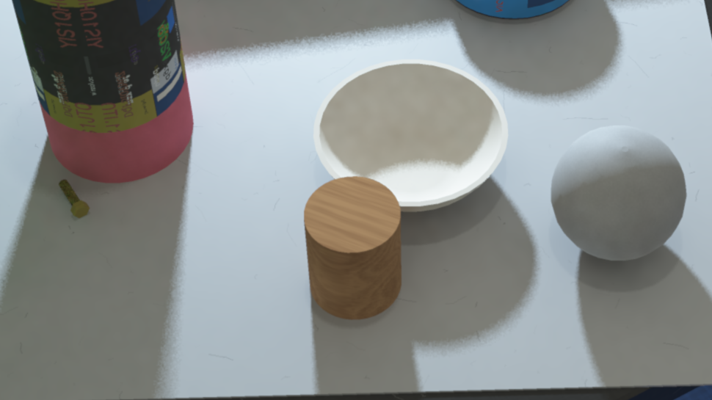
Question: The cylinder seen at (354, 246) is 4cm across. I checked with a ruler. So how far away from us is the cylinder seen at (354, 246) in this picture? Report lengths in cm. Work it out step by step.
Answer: Actual size ≈ 4.0 cm (as stated)
Endpoints: (306, 248), (400, 247)
Size in pixels = √((400 - 306)² + (248 - 247)²) = 94 px
Focal length ≈ 1600 px
Depth = focal length × actual size / size in pixels = 1600 × 4.0 / 94 = 68.1 cm
